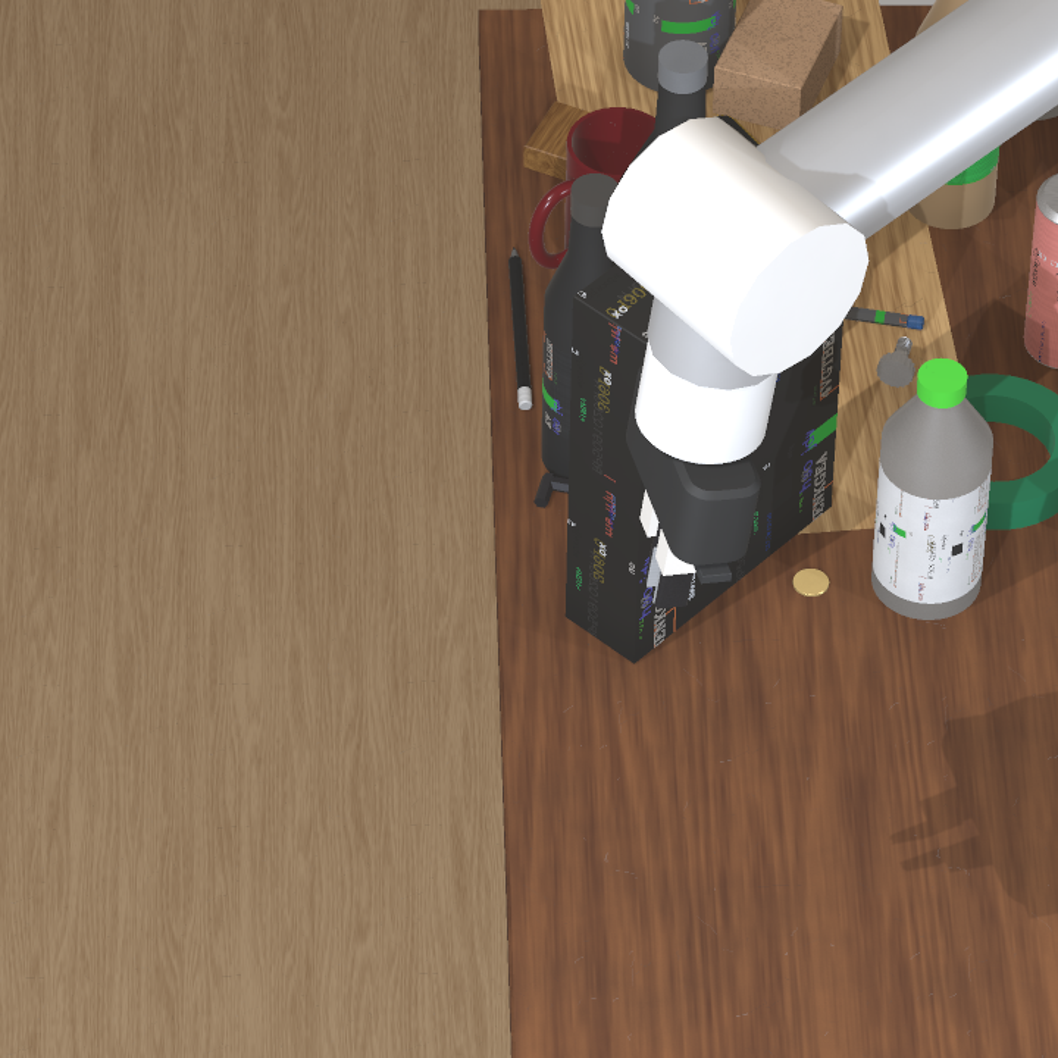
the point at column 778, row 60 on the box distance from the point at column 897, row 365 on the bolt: 0.9 ft
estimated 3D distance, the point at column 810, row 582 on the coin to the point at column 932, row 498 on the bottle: 0.4 ft
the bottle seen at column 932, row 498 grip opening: 0.2 ft
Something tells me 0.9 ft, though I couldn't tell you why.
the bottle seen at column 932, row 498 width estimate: 0.2 ft
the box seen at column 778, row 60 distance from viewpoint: 14.7 ft
